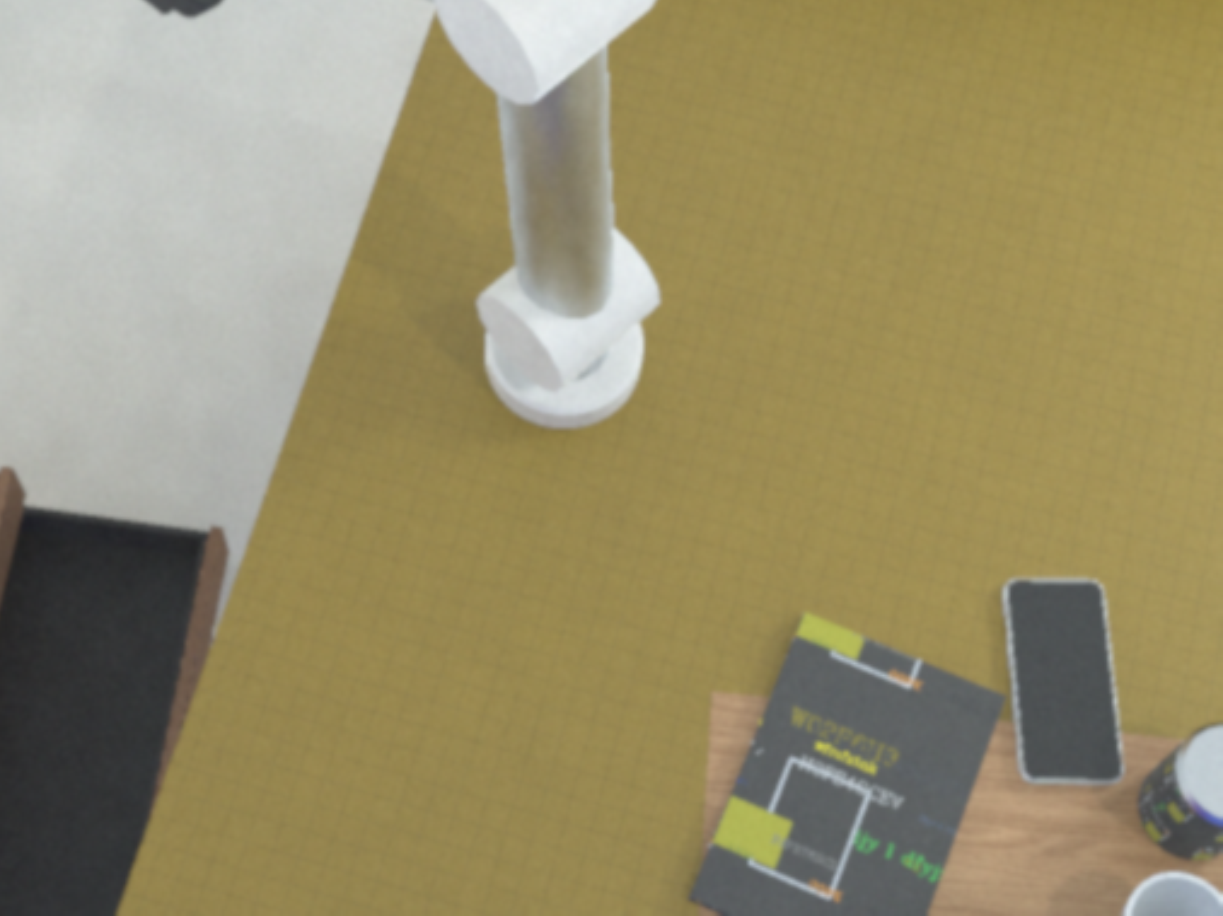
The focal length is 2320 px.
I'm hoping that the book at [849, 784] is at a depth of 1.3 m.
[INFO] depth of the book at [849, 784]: 1.7 m
